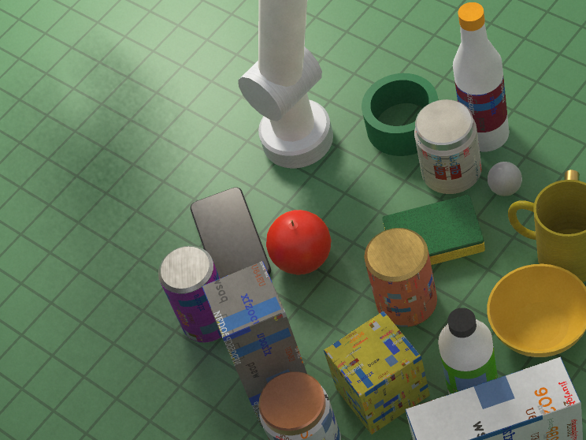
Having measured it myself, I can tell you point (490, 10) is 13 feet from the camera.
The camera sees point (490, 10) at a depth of 13 feet.
